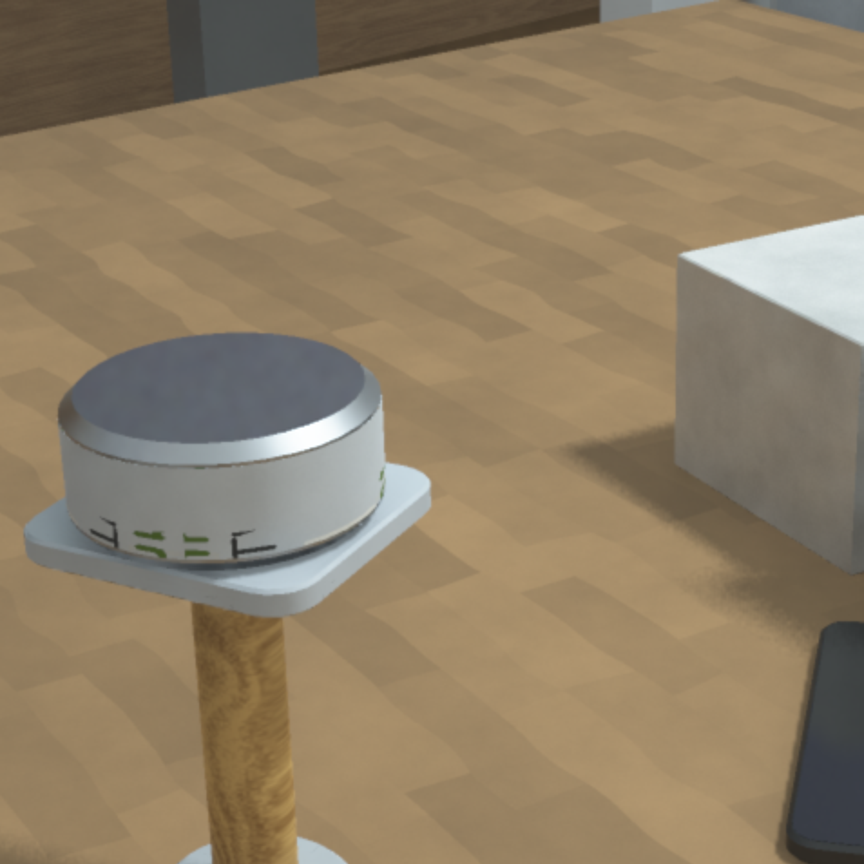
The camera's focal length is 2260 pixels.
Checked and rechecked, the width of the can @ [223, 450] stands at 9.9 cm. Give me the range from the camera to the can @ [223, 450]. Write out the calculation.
Actual size ≈ 9.9 cm (from the question)
Opposite edges: (61, 458), (383, 444)
Apparent size = sqrt((383 - 61)^2 + (458 - 444)^2) = 322 px
Distance from the camera = focal length * actual size / apparent size = 2260 * 9.9 / 322 = 69.5 cm
